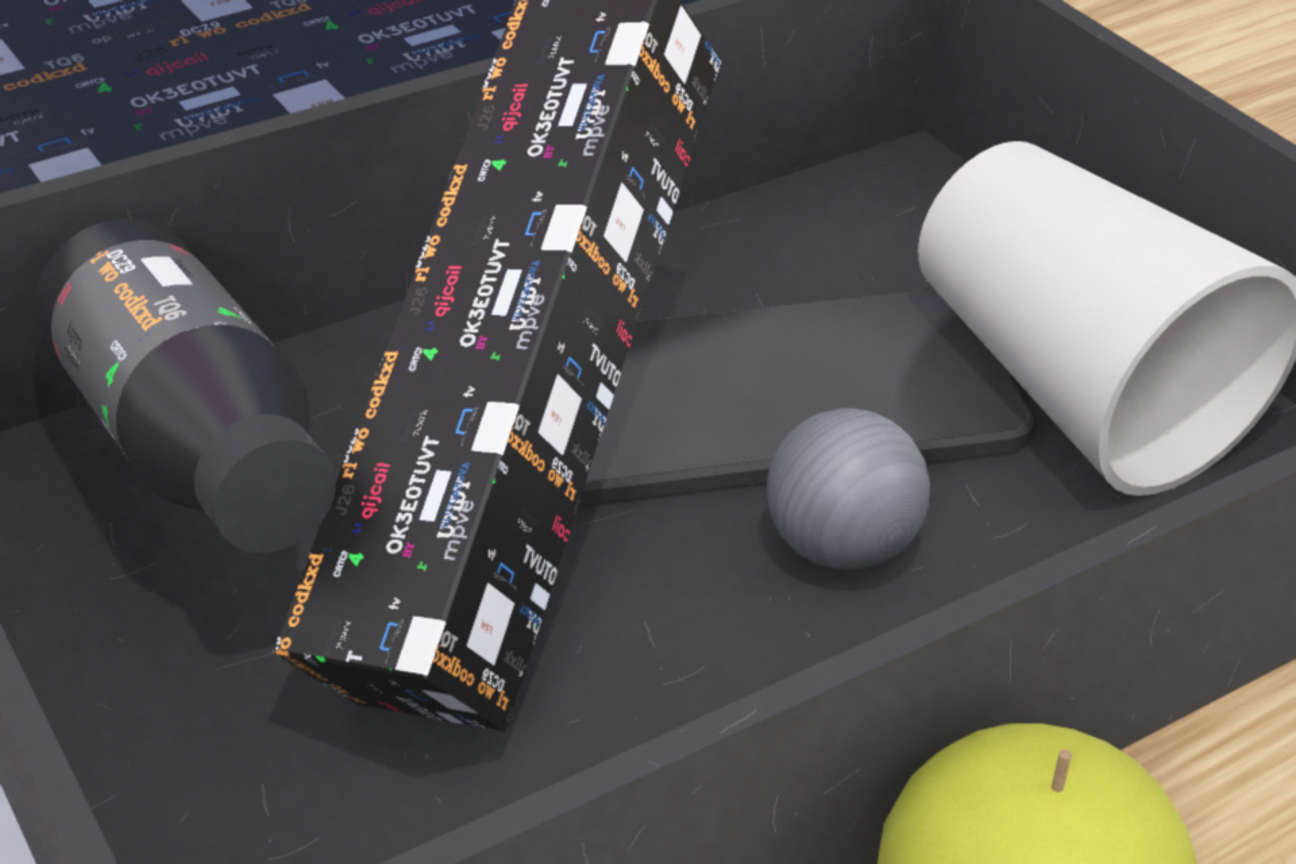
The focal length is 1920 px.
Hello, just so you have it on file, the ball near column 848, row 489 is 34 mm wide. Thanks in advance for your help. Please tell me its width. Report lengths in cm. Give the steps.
True size ≈ 3.4 cm, as given
There's nothing to calculate: the width is 3.4 cm.
